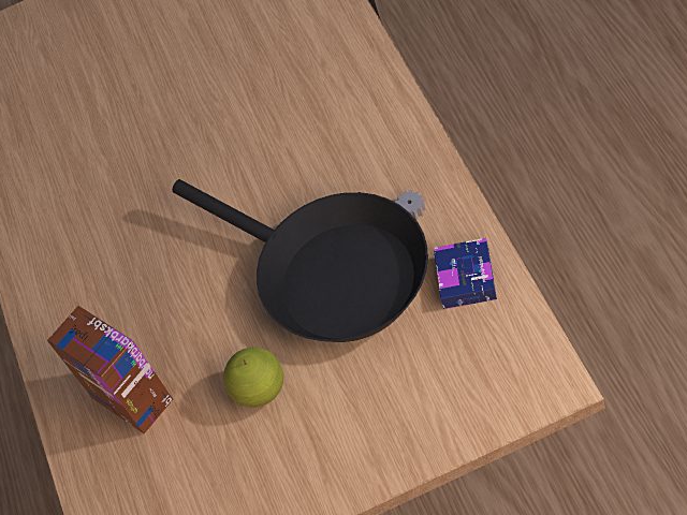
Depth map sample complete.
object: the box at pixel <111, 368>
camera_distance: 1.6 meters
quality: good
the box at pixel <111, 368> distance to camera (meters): 1.6
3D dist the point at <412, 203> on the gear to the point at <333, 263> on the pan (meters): 0.12
